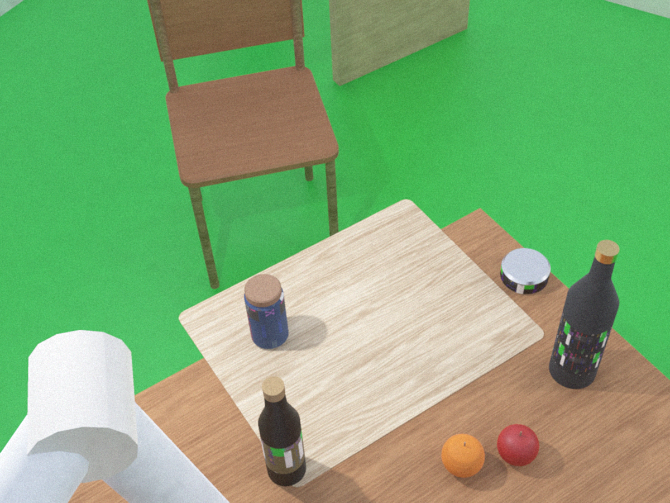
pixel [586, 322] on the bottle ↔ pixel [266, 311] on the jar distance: 1.6 ft
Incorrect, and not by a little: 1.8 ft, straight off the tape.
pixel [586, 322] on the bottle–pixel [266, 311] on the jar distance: 1.8 ft
